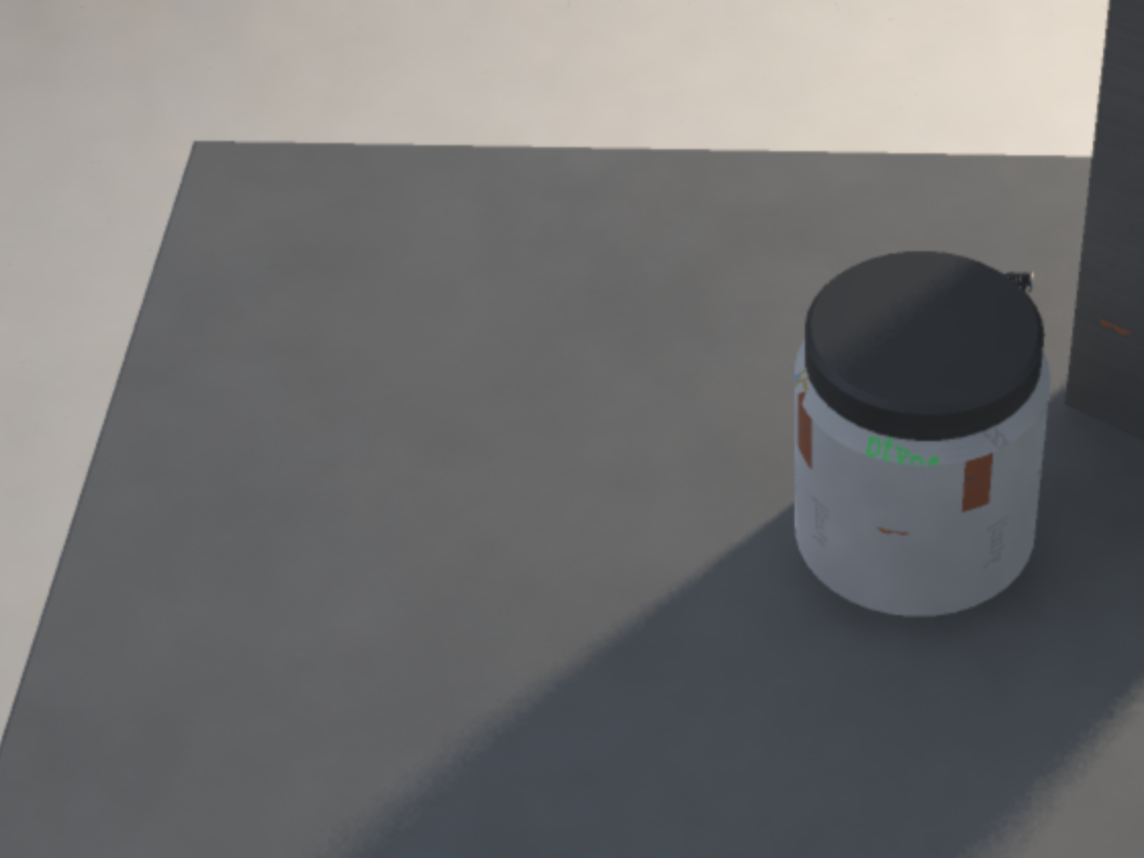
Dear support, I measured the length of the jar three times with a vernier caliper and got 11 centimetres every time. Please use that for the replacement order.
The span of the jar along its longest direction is 11 centimetres.
